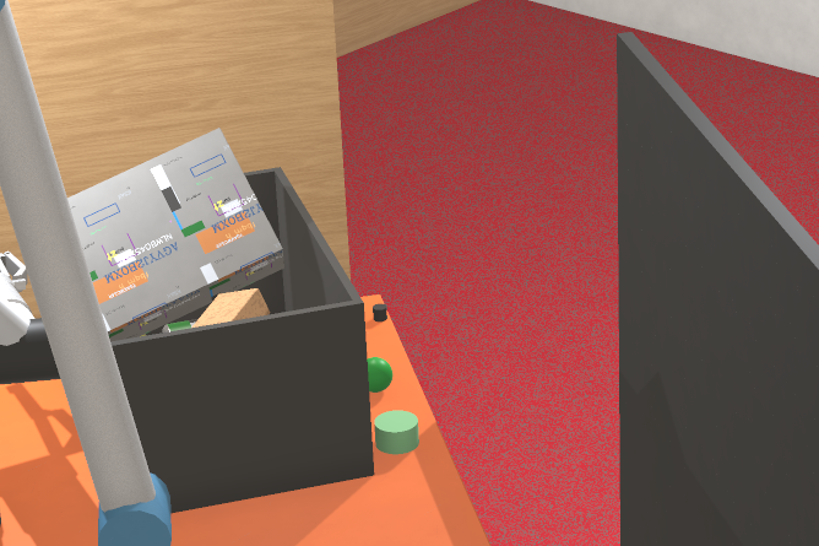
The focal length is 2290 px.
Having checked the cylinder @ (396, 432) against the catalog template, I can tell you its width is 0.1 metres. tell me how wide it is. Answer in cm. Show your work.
Actual span = 10.0 cm (given)
So the width is 10.0 cm.
